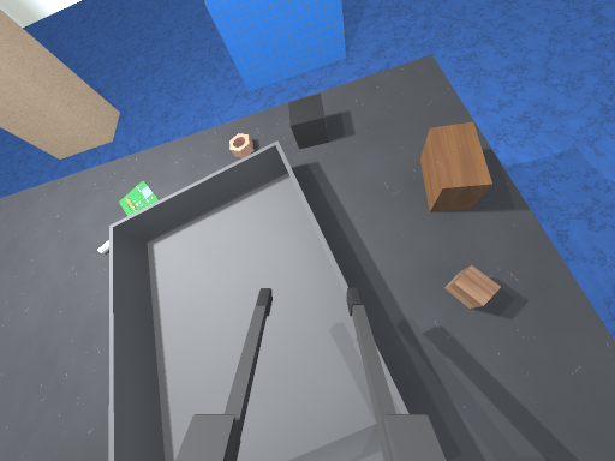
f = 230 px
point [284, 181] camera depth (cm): 32.8
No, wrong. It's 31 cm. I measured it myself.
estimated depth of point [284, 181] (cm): 31
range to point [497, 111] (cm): 101.2
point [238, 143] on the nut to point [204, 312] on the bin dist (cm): 24.2
